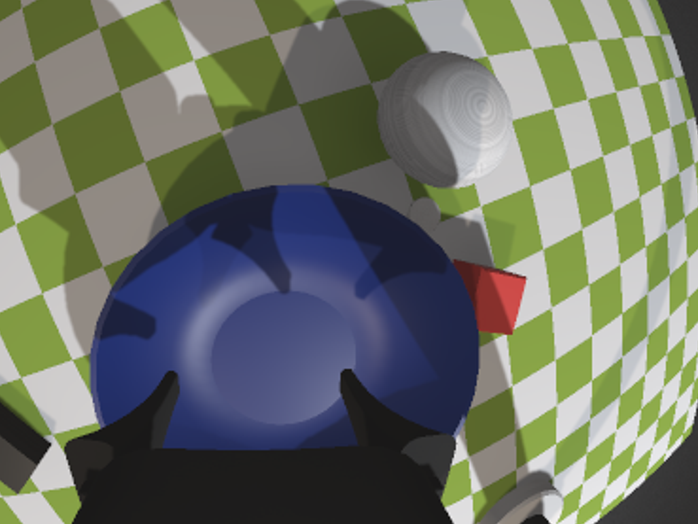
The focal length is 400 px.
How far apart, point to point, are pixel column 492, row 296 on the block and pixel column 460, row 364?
I get 3.9cm.
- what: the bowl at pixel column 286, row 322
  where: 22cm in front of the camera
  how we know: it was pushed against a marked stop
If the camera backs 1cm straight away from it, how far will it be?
That would be 23cm.
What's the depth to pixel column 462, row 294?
That's 19.2cm.
